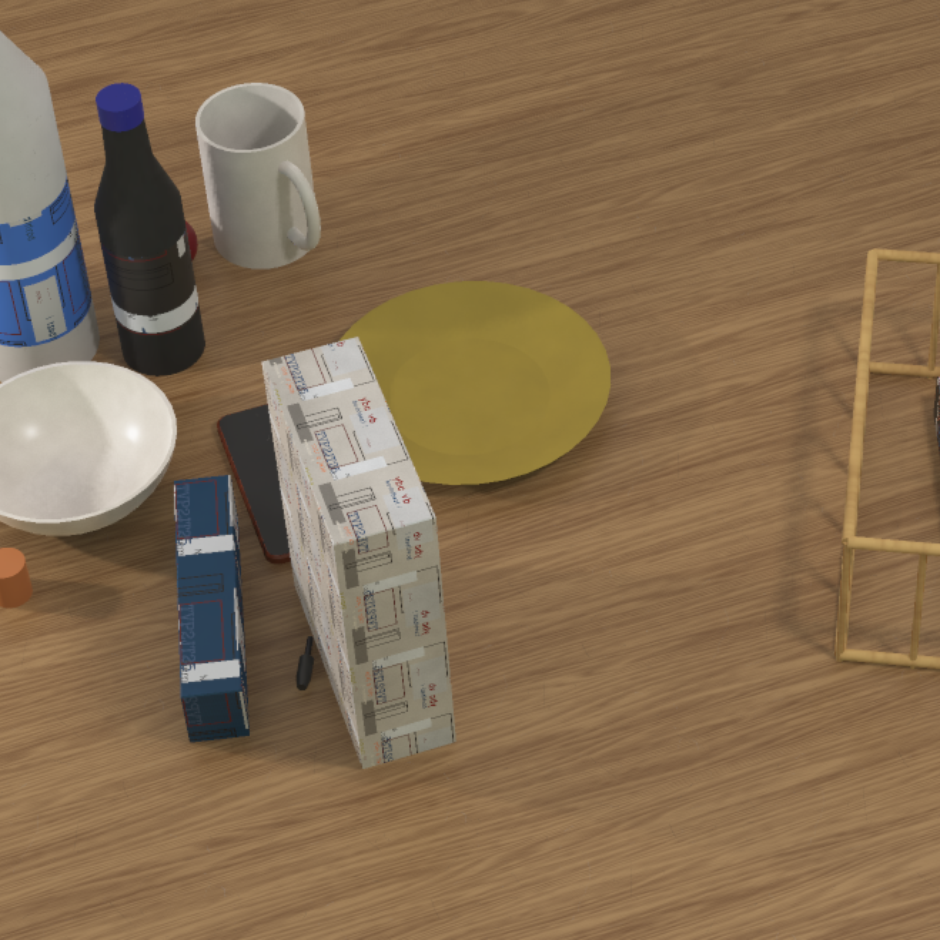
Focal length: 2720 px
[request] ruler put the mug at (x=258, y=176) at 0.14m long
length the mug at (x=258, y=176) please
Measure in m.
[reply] 0.14m end to end.
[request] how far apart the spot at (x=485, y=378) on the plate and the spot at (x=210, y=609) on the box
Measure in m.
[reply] It comes to 0.31m.
